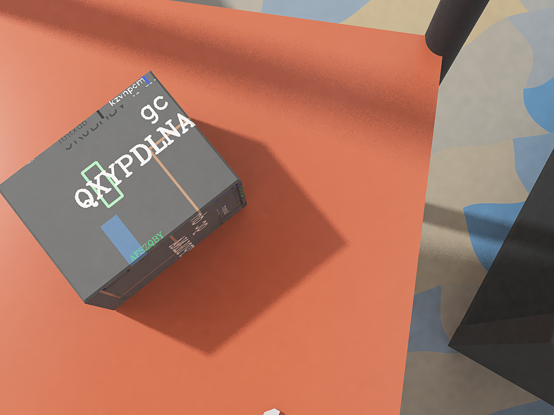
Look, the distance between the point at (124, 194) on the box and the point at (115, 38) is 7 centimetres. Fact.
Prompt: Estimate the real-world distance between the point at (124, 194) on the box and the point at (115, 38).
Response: 7 centimetres

